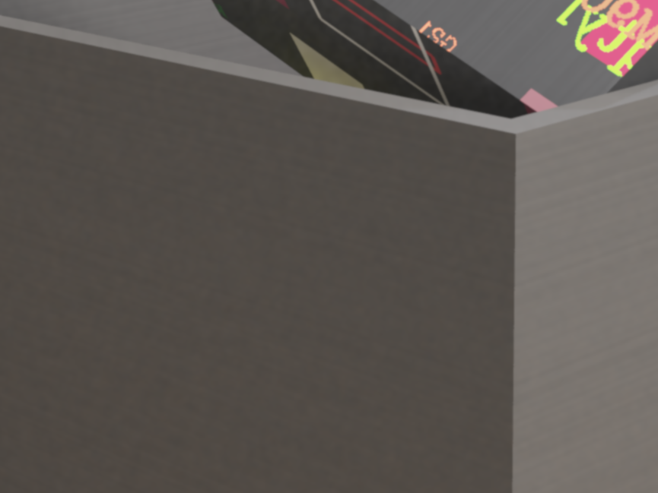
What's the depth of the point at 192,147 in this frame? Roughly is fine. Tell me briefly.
Depth: 0.52m.
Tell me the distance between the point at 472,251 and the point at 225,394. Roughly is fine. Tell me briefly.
0.1m
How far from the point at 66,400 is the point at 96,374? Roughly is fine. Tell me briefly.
About 0.02m, straight-line.
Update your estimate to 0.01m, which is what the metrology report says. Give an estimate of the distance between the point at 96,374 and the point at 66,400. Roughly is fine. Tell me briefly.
I get 0.01m.
